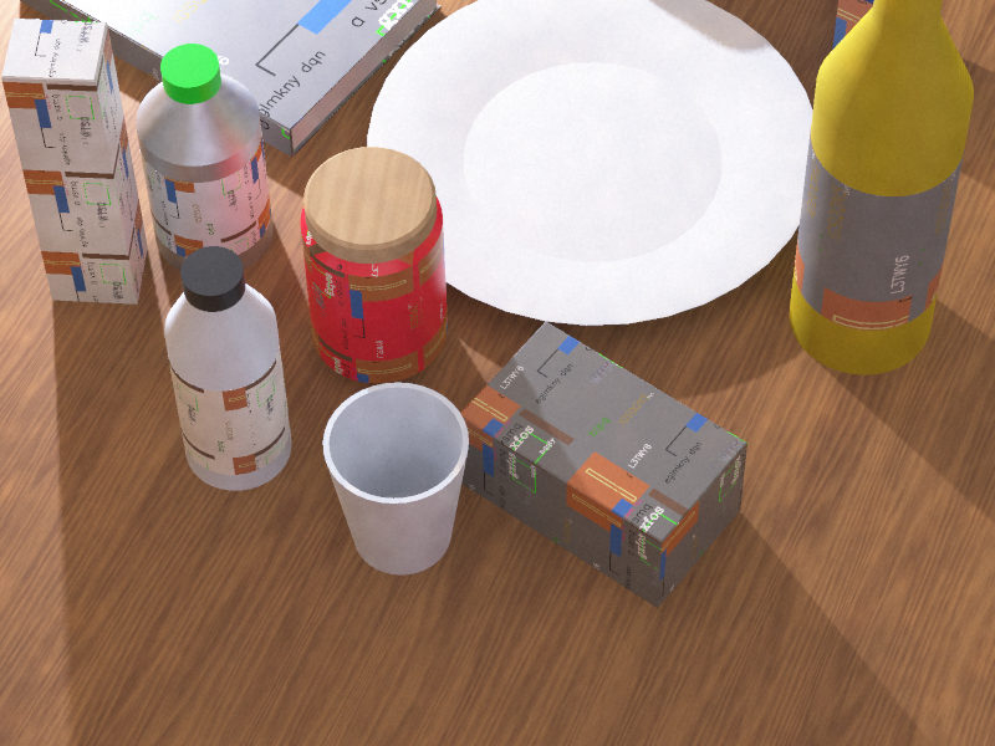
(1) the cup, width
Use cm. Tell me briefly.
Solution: It's about 7 cm across.
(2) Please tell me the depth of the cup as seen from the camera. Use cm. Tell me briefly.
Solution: It's about 147 cm away.
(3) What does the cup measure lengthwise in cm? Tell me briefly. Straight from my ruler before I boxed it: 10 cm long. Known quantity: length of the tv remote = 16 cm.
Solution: 10 cm end to end.
